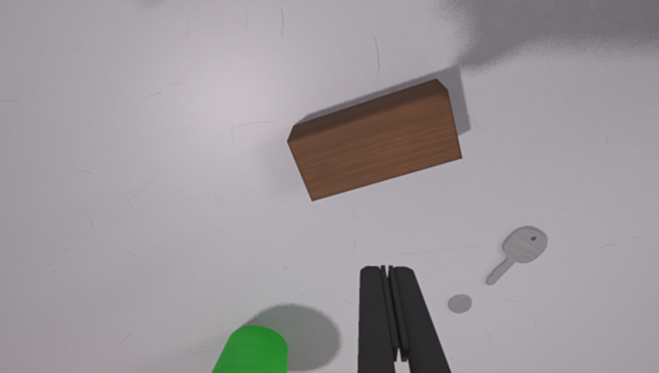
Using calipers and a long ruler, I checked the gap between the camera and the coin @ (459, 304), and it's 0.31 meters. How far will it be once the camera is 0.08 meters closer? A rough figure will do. 0.23 meters
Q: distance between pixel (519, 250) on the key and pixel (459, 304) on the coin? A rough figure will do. ~0.06 meters
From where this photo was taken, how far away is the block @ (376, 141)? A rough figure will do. ~0.22 meters
